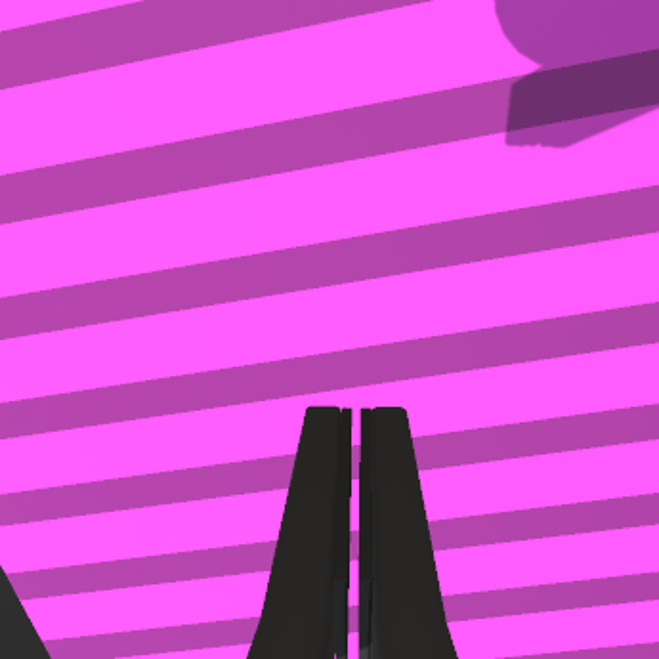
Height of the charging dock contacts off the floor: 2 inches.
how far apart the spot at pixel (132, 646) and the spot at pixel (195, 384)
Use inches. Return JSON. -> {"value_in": 3.3}
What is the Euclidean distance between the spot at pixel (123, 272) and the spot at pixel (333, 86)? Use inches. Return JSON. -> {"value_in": 2.2}
